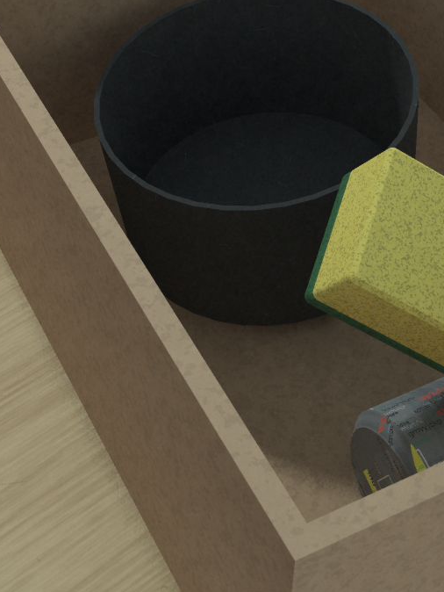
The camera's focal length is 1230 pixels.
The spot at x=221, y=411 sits 43 centimeters from the camera.
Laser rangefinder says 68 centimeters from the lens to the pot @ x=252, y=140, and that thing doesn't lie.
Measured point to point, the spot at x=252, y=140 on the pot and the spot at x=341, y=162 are 5 centimeters apart.
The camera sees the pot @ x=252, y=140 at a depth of 68 centimeters.
